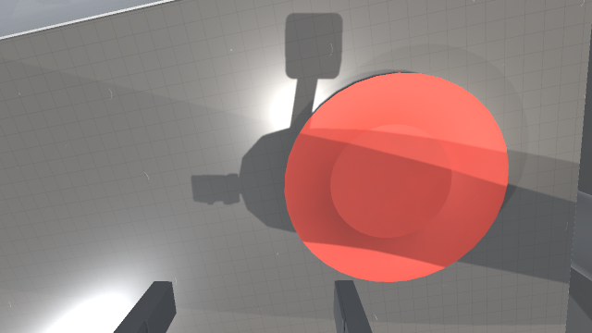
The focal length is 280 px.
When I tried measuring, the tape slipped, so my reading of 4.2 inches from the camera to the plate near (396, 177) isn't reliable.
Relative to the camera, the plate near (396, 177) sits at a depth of 9.6 inches.
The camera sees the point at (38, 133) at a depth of 9.8 inches.
